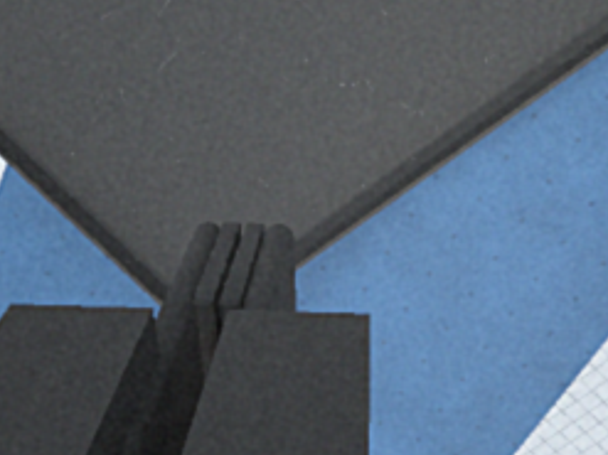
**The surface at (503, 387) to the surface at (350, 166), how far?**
15.2 cm.

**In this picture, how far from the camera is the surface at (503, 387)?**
44 cm.

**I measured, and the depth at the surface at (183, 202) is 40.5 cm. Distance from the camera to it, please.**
40.5 cm.

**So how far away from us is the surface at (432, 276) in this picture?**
41 cm.

